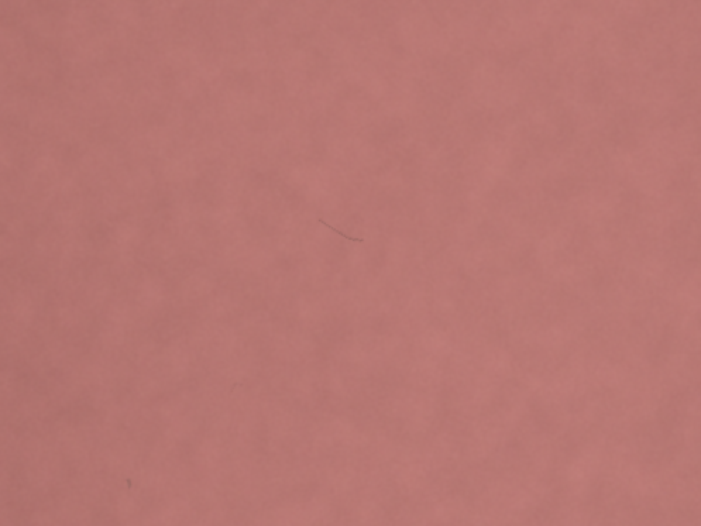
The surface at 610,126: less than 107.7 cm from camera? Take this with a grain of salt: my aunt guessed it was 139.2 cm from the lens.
Yep
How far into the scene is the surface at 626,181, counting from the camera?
19.5 cm
